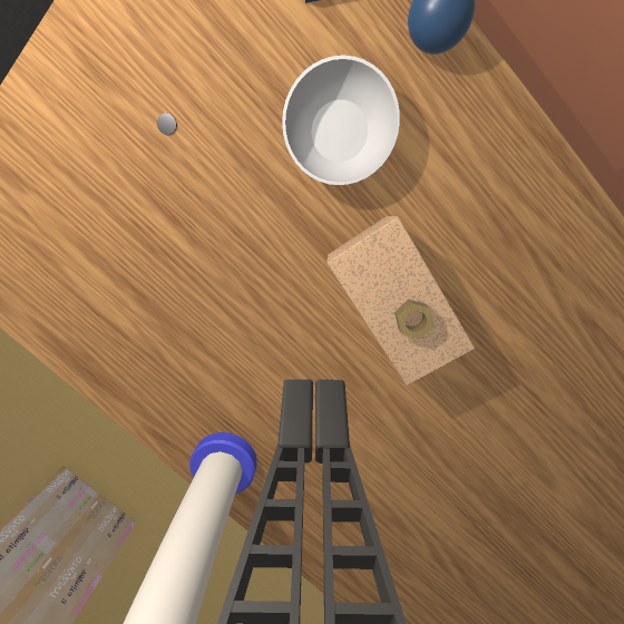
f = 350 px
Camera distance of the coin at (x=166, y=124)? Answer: 38.3 centimeters
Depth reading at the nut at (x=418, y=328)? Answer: 34.8 centimeters
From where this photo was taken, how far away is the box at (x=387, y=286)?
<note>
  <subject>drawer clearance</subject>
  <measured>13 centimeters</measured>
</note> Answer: 34.8 centimeters
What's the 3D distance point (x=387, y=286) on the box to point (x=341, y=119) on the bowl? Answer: 18.4 centimeters
